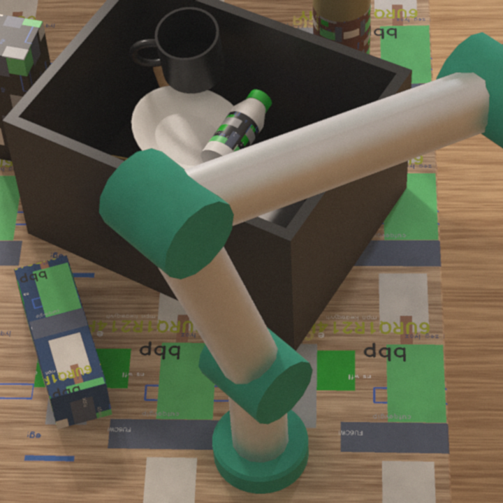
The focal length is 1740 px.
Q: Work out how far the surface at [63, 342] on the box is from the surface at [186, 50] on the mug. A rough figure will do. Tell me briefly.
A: Somewhere around 0.4 meters.
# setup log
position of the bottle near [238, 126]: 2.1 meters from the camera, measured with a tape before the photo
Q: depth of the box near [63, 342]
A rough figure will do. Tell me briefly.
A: 2.1 meters from the camera.
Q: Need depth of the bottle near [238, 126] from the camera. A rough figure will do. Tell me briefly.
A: Depth: 2.1 meters.
